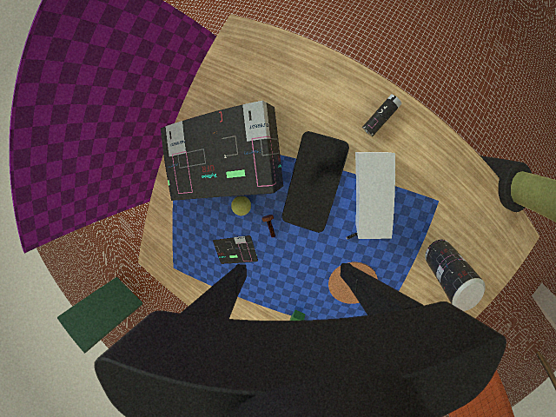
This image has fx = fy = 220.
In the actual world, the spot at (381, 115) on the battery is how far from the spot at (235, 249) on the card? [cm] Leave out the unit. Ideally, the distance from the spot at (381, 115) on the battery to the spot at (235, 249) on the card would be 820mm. 34.2
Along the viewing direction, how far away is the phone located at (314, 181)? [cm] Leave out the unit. 33.5
